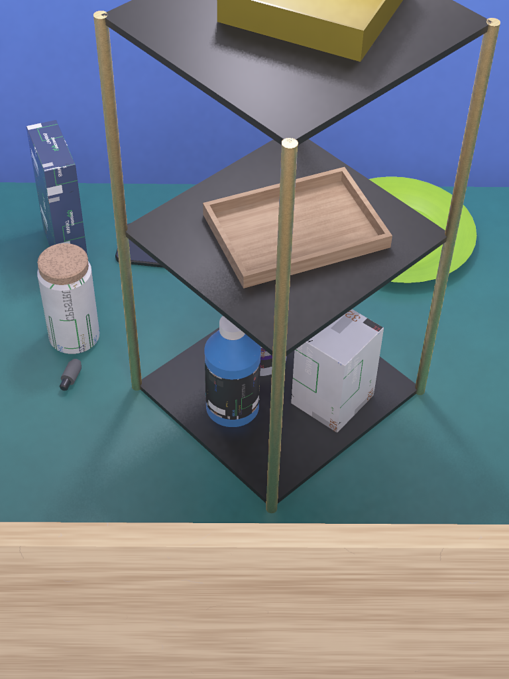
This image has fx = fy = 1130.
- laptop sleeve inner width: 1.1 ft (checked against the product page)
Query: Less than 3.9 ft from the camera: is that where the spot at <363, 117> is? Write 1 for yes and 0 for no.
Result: 0
